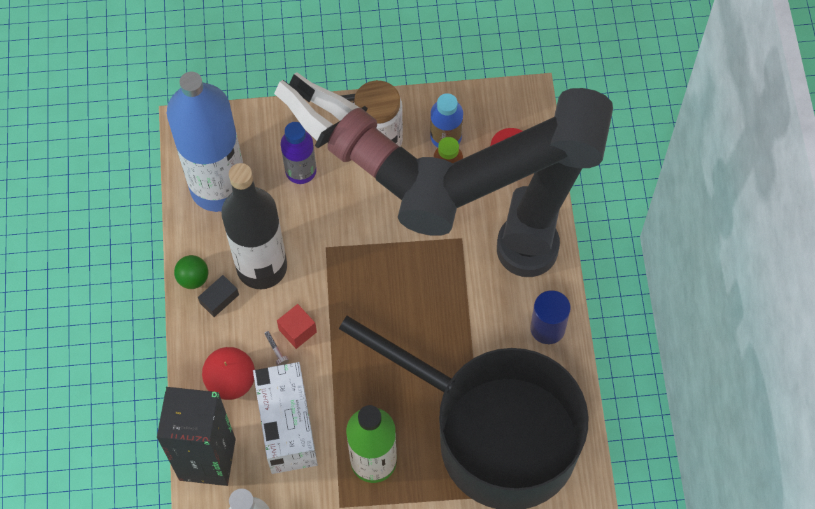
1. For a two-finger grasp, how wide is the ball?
roughly 0.05 m
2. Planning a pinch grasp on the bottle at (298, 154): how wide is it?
roughly 0.05 m
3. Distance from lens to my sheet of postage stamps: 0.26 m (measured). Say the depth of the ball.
roughly 2.23 m
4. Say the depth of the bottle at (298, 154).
roughly 2.25 m
